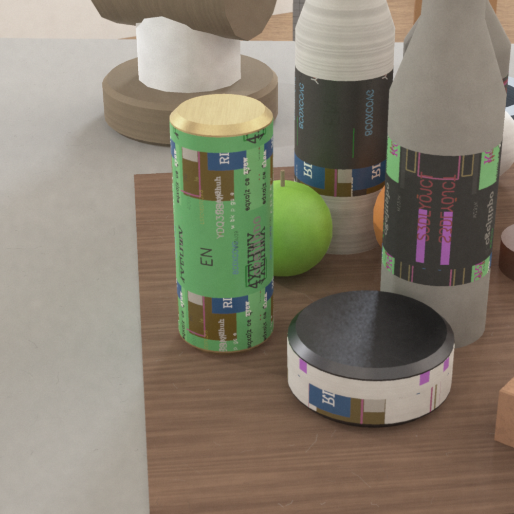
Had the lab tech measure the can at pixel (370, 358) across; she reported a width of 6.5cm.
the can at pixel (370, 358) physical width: 6.5cm
